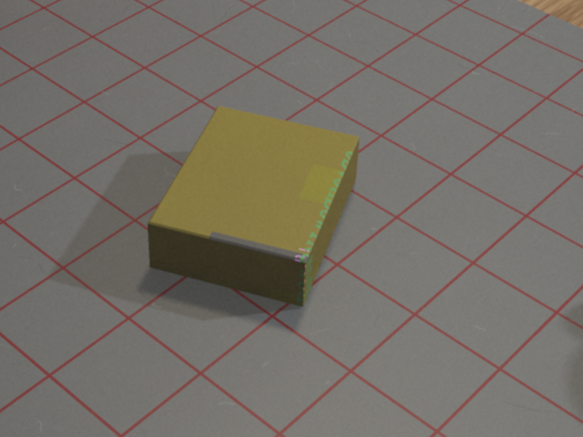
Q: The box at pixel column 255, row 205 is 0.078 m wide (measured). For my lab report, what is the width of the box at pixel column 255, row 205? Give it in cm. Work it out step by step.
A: True size: about 7.8 cm (as stated)
So the width is 7.8 cm.
